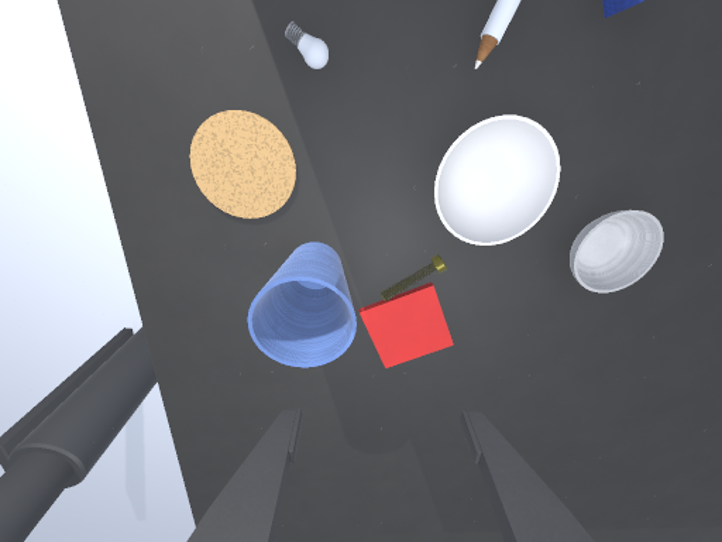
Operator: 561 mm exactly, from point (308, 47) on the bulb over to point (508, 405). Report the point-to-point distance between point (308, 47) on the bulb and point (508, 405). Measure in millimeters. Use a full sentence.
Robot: The distance from point (308, 47) on the bulb to point (508, 405) is 561 mm.
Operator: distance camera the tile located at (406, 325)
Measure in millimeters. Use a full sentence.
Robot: The range from the camera to the tile located at (406, 325) is 416 mm.
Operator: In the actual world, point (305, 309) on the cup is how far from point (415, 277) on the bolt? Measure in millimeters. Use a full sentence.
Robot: Point (305, 309) on the cup and point (415, 277) on the bolt are 139 mm apart.
